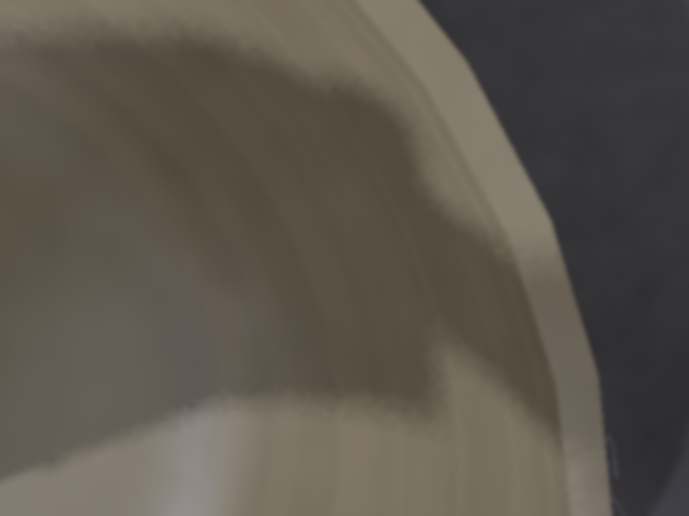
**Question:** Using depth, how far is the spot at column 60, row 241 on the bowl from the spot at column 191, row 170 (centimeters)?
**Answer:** 1.6 centimetres

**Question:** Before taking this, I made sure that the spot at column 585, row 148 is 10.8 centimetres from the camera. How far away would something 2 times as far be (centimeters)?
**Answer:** 21.6 centimetres

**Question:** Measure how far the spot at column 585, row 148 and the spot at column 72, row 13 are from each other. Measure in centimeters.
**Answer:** 5 centimetres

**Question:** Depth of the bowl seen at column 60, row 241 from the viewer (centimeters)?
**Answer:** 10.6 centimetres

